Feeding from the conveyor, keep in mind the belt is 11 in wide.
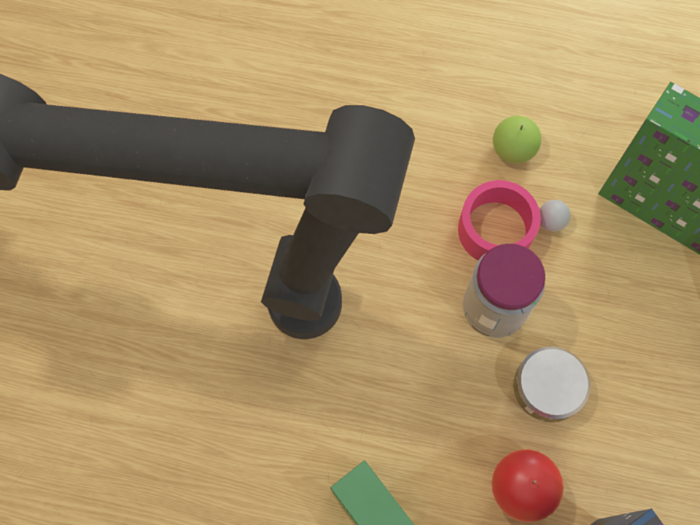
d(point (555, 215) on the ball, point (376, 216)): 19.1 in
